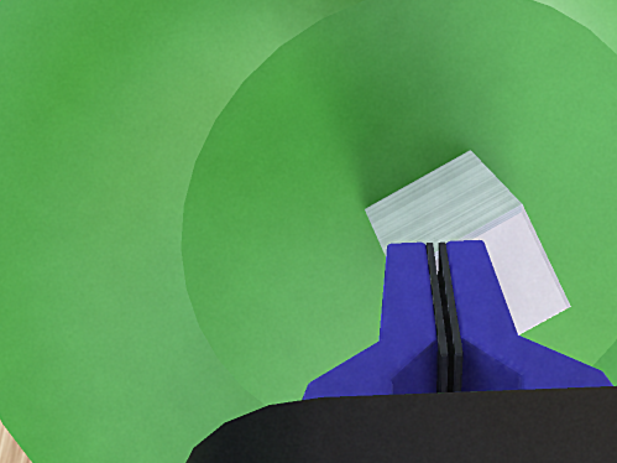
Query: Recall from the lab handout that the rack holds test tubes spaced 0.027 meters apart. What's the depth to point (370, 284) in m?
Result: 0.18 meters.
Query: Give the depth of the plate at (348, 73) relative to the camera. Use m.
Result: 0.159 meters.
